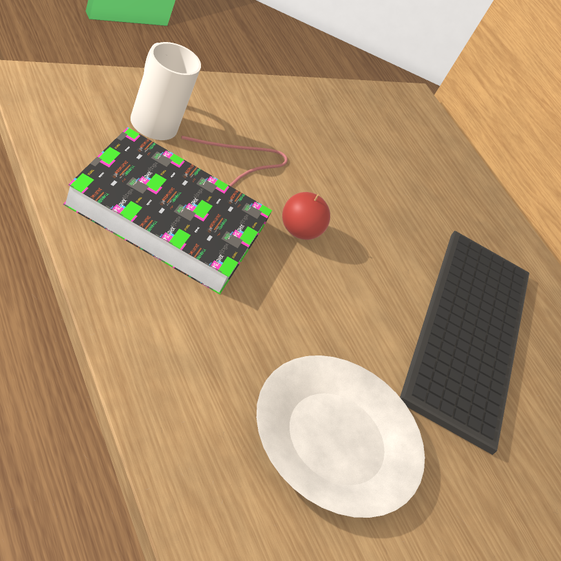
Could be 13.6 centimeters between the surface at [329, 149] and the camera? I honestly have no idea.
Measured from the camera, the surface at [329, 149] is 127.1 centimeters away.
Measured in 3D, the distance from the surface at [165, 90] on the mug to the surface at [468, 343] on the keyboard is 51.4 centimeters.
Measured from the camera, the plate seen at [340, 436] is 91 centimeters away.
